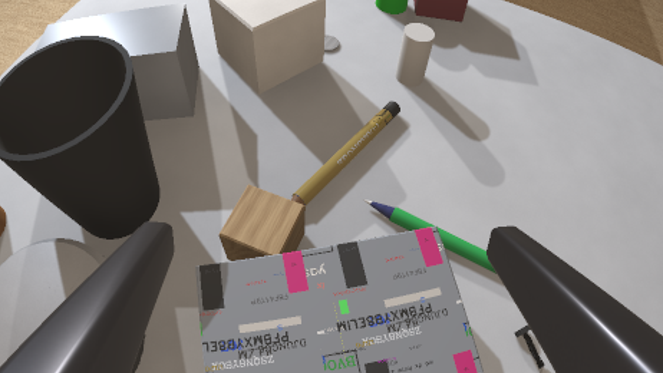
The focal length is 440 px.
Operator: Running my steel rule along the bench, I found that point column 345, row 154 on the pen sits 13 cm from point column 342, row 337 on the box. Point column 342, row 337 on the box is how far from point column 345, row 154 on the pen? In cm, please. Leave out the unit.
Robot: 13
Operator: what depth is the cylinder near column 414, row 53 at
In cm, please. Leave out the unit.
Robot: 30
